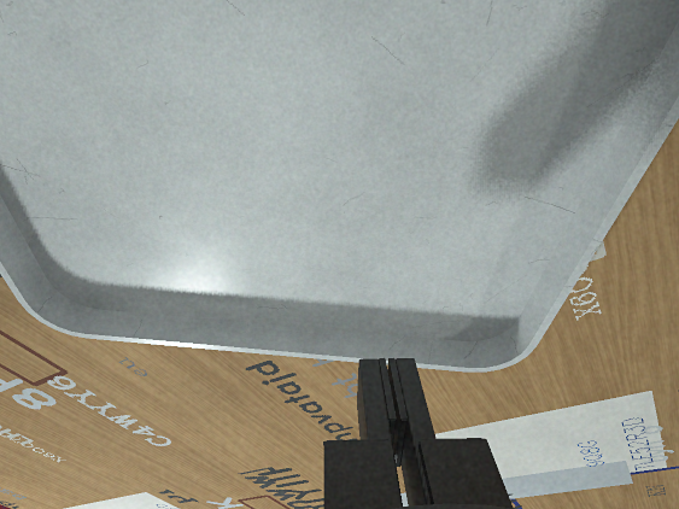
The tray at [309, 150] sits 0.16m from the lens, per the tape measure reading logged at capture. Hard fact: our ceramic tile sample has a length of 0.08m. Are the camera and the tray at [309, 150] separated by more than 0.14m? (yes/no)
Yes
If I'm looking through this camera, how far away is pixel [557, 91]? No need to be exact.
0.14m
